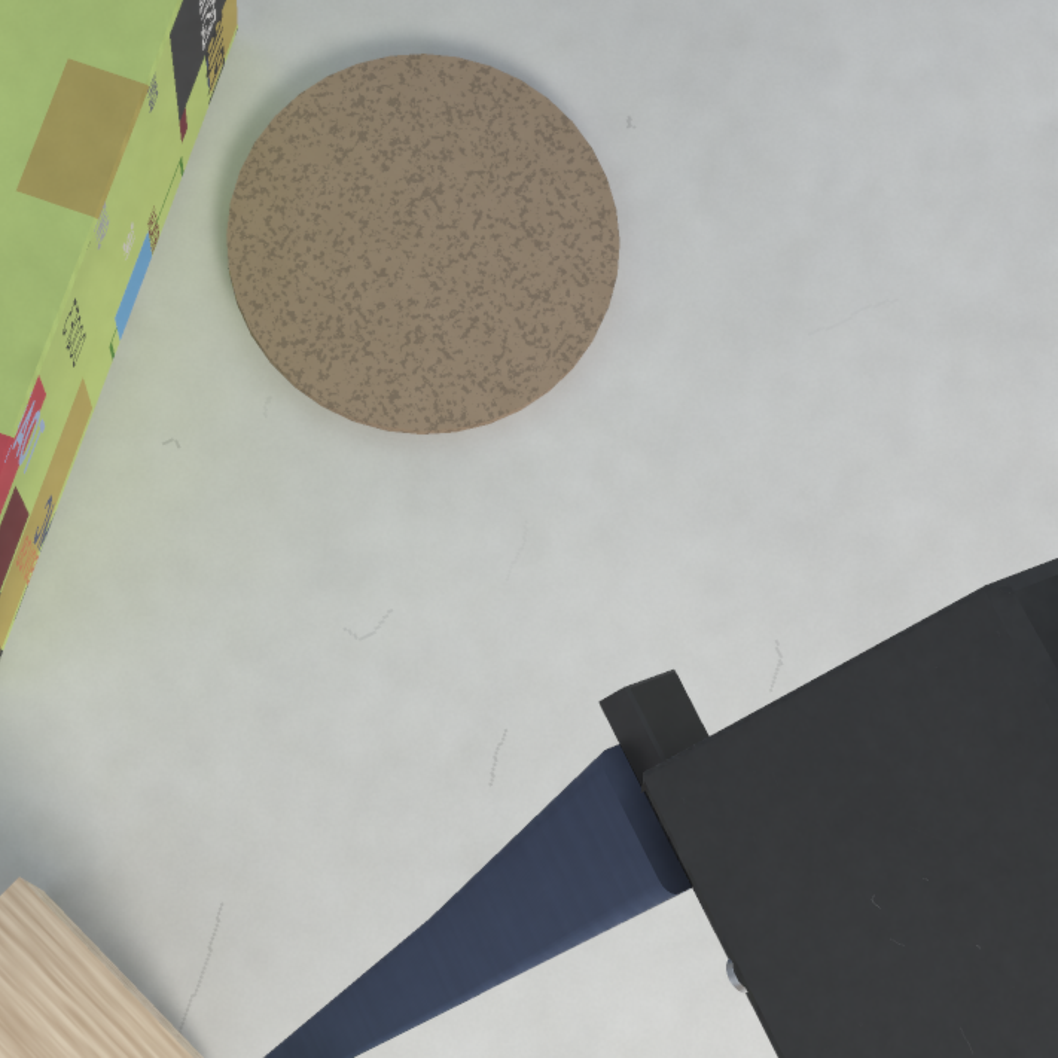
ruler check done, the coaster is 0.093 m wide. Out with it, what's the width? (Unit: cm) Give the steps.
Real size ≈ 9.3 cm (as stated)
So the width is 9.3 cm.
